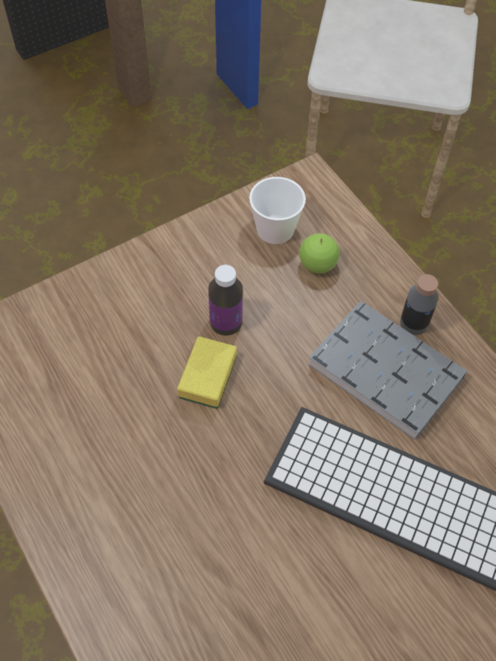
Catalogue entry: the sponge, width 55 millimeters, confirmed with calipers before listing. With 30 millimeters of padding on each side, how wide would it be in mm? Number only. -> 115
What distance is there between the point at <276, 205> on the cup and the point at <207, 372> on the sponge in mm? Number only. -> 289
